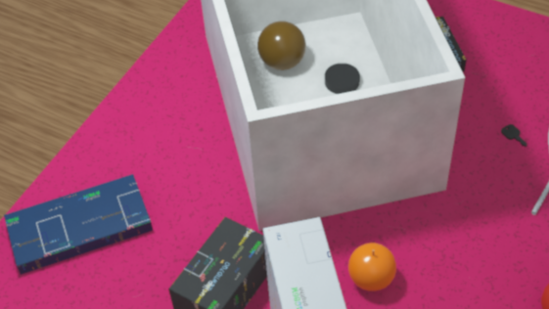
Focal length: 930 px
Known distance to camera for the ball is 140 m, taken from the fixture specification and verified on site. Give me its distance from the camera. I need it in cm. It looks closer to 135 centimetres, so I'd double-check that 140 m.
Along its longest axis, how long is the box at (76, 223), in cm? Probably 18 centimetres.
